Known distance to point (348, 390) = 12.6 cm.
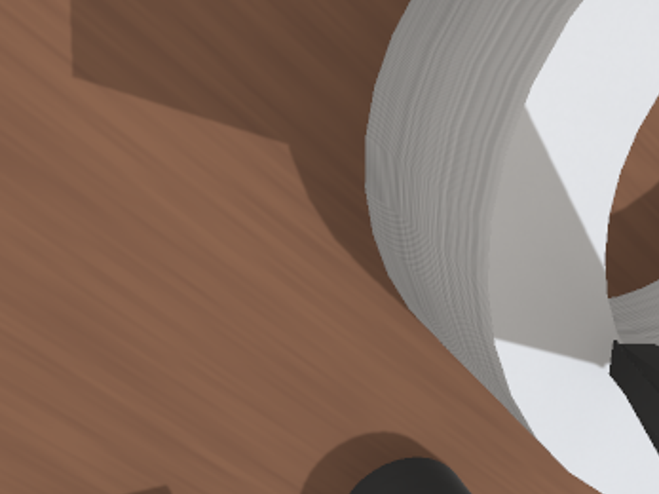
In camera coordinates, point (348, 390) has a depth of 12.6 cm.
